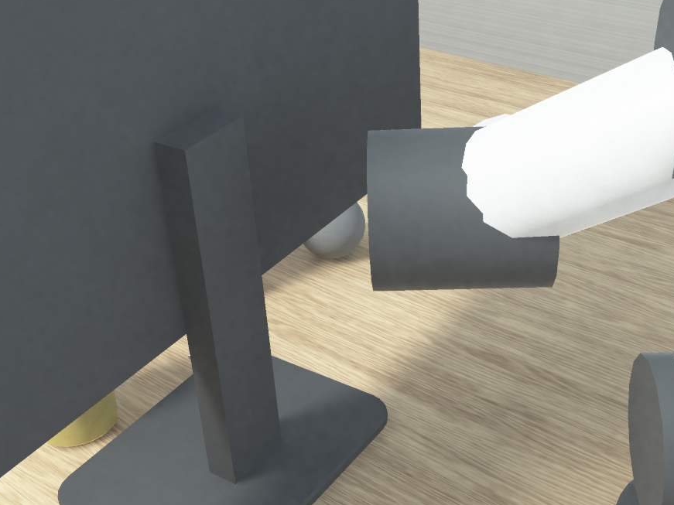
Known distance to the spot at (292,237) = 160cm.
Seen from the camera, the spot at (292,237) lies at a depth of 160cm.
